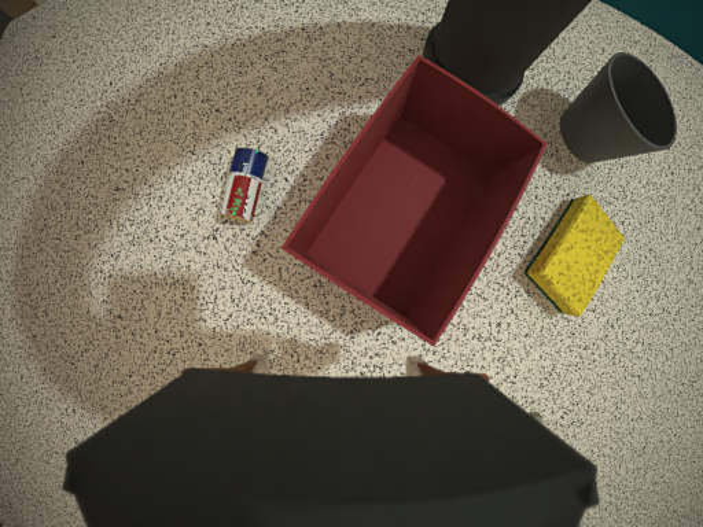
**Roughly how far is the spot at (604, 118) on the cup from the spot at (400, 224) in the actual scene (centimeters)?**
Approximately 17.9 cm

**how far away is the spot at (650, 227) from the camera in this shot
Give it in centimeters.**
Approximately 25 cm

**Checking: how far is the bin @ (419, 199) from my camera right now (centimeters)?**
Approximately 24.4 cm

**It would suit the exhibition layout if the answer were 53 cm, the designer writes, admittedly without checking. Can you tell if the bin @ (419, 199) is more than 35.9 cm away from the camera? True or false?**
False

